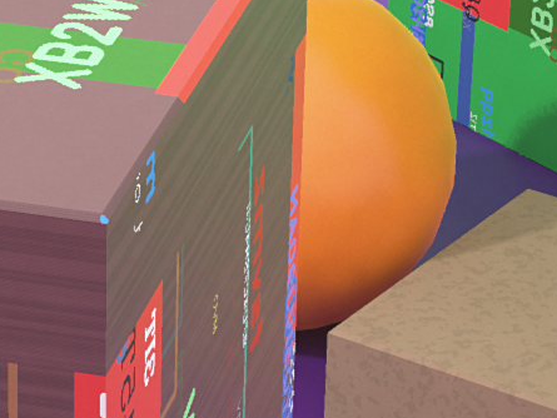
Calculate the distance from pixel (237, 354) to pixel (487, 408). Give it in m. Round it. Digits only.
0.18
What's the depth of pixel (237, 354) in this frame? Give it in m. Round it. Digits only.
0.41
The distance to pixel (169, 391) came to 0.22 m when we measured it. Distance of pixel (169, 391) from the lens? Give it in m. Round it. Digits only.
0.22
